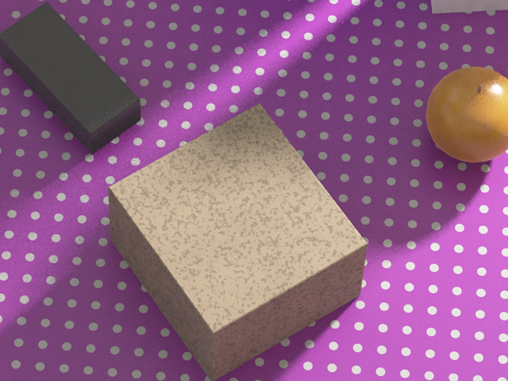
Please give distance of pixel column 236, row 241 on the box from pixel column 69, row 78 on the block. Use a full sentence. A string stretched from pixel column 236, row 241 on the box to pixel column 69, row 78 on the block would measure 0.22 m.
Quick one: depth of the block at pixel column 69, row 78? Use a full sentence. The z-distance from the camera to the block at pixel column 69, row 78 is 2.06 m.
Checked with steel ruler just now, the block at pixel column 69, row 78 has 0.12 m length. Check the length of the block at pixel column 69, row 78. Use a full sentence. The true length of the block at pixel column 69, row 78, not its pixel size, is 0.12 m.
